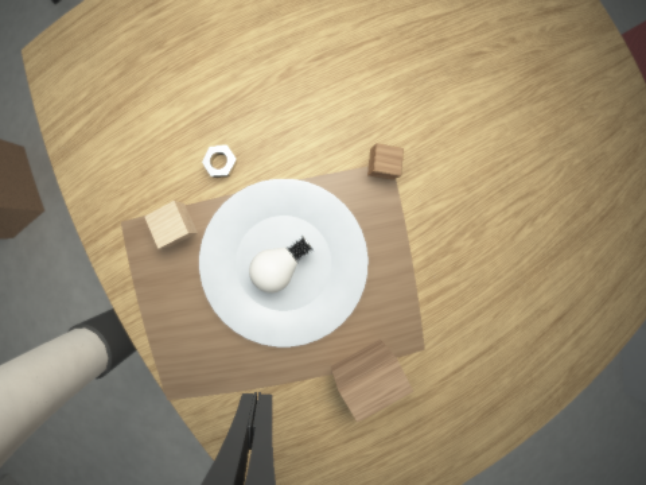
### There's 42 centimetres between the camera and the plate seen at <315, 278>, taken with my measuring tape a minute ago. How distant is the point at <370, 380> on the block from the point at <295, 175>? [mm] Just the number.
260

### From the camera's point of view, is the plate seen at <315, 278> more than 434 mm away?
no

